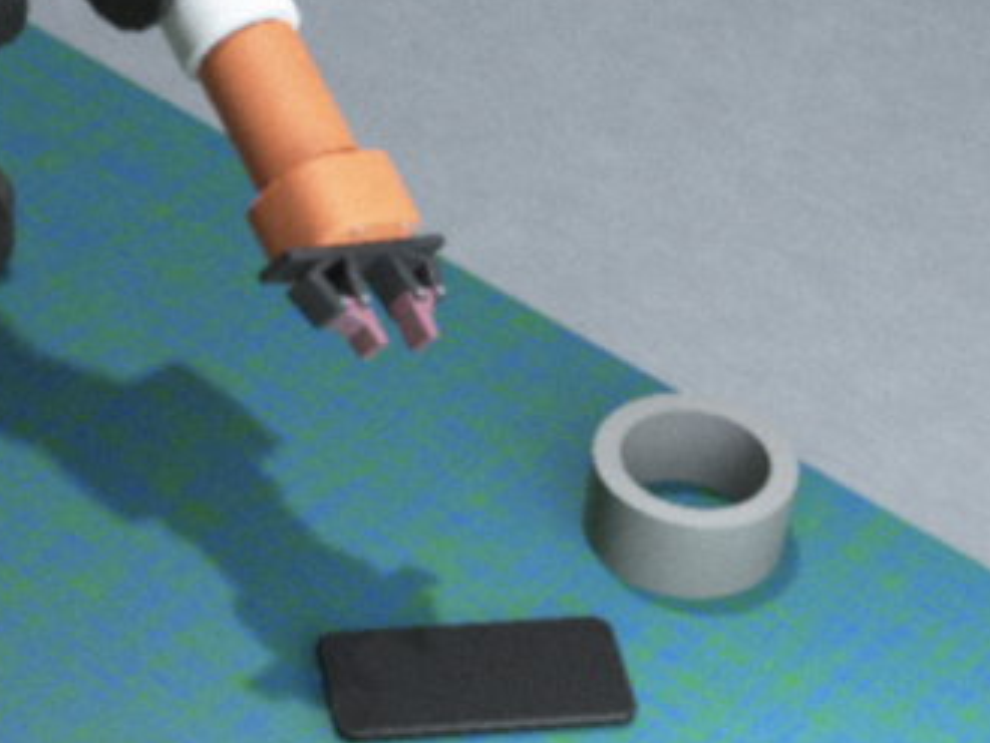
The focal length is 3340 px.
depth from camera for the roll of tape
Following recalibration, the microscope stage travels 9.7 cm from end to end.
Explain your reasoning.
Real size ≈ 10.0 cm
Endpoints: (587, 478), (789, 512)
Apparent size = √((789 − 587)² + (512 − 478)²) = 205 px
Distance = focal length × real size ÷ apparent size = 3340 × 10.0 ÷ 205 = 162.9 cm
